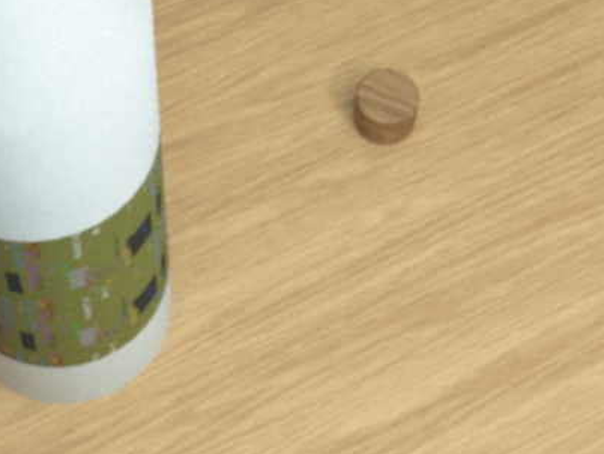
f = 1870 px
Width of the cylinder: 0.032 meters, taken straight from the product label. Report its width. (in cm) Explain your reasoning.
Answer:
Physical span = 3.2 cm (given)
There's nothing to calculate: the width is 3.2 cm.
